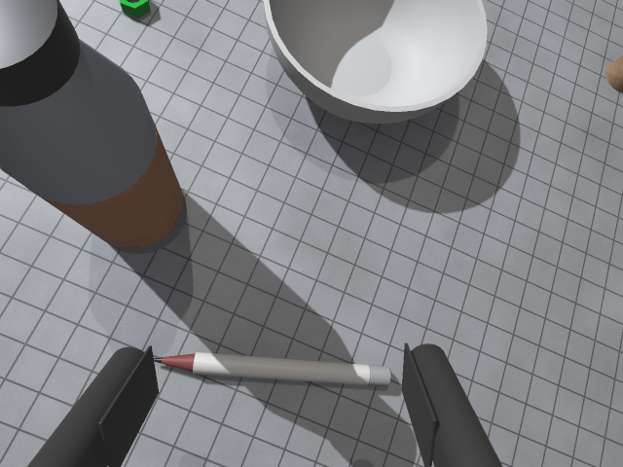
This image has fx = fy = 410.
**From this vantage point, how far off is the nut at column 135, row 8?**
0.245 meters.

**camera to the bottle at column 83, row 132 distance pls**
0.112 meters.

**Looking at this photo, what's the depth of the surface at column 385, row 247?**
0.245 meters.

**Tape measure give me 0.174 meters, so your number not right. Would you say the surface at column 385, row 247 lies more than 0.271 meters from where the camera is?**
No.

